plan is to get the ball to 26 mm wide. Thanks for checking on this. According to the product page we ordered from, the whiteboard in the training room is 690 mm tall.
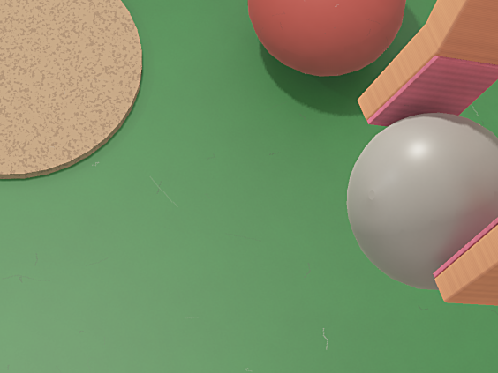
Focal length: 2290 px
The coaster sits 910 mm from the camera.
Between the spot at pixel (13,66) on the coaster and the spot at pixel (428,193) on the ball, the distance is 435 mm.
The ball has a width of 39 mm.
